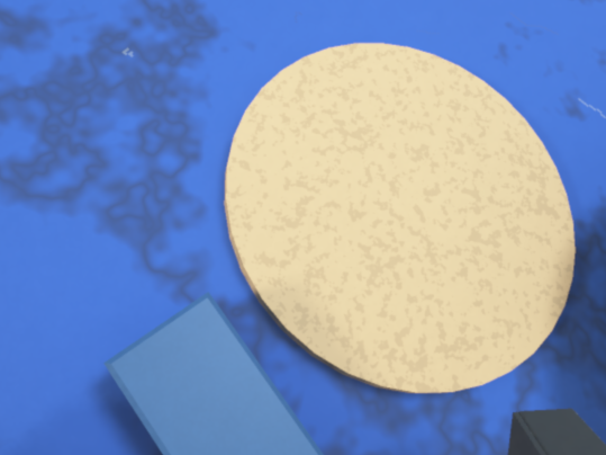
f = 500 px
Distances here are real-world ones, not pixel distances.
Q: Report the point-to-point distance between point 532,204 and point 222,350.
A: about 9.6 centimeters
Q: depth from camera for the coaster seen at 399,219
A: about 12.7 centimeters
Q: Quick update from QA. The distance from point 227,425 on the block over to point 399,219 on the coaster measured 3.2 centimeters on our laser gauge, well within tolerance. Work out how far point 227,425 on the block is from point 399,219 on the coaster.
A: 3.2 centimeters
